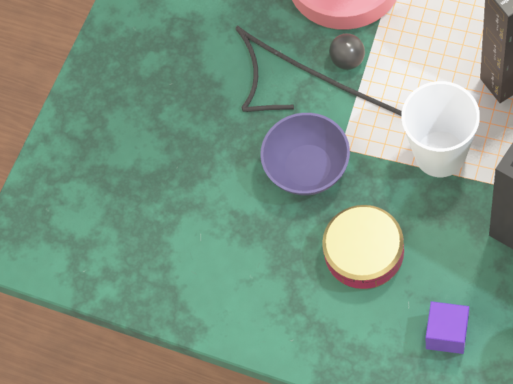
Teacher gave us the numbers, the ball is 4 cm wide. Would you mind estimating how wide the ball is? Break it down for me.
True size = 4.0 cm (from the question)
Answer: 4.0 cm
